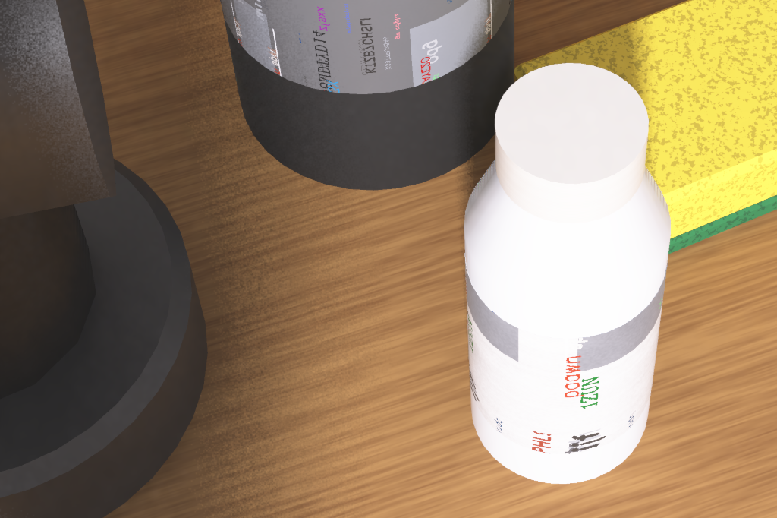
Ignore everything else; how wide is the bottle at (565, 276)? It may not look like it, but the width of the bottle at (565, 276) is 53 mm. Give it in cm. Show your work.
Actual size: about 5.3 cm (from the question)
So the width is 5.3 cm.
